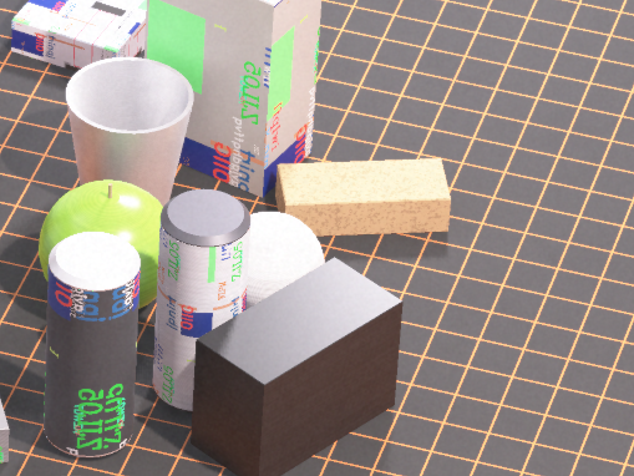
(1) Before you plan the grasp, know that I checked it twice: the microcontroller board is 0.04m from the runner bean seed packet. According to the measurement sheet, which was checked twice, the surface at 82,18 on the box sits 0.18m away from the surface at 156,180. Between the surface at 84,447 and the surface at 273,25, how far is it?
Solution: Approx. 0.3m
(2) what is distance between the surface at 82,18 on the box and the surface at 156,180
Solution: 0.18m
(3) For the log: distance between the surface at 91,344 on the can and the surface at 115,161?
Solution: Approx. 0.22m
